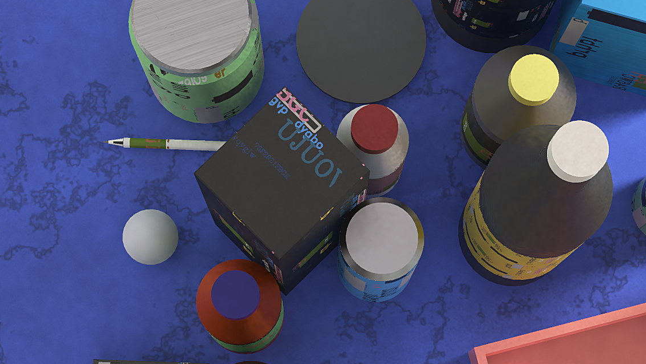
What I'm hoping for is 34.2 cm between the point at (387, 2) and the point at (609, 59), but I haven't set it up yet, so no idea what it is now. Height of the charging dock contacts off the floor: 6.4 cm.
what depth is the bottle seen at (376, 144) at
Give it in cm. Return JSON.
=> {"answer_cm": 101.2}
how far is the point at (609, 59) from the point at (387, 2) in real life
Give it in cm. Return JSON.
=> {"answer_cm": 17}
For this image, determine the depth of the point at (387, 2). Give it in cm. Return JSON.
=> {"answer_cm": 115.7}
